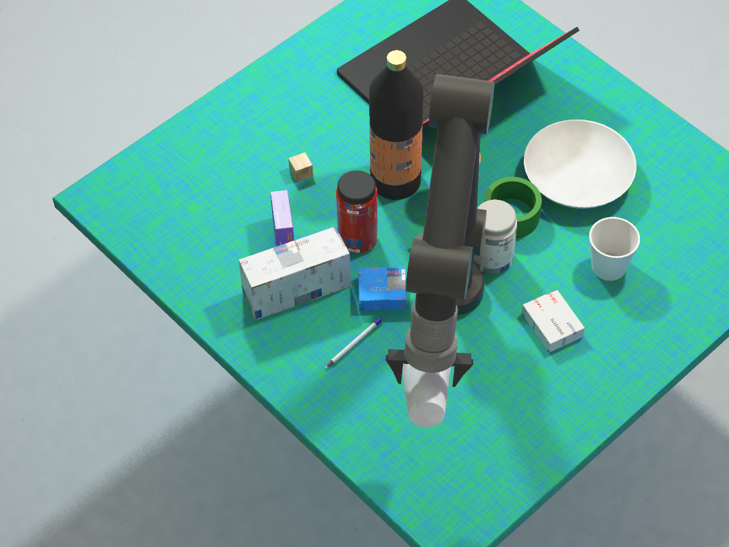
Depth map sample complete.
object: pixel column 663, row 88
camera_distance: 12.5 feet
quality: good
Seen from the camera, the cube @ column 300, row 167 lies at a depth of 9.2 feet.
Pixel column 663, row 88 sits 12.5 feet from the camera.
